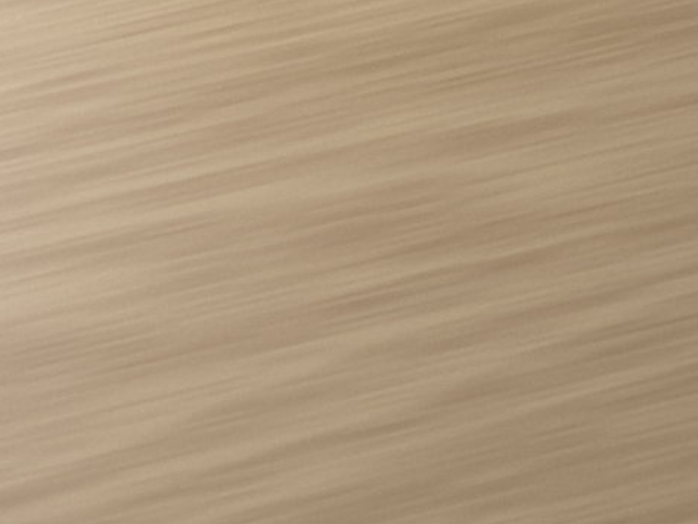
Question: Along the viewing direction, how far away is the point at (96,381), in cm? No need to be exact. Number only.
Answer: 39

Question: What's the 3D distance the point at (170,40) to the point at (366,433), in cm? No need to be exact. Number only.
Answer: 8

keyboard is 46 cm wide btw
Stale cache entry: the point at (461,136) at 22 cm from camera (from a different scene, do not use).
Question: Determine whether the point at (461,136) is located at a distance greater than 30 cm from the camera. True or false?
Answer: true

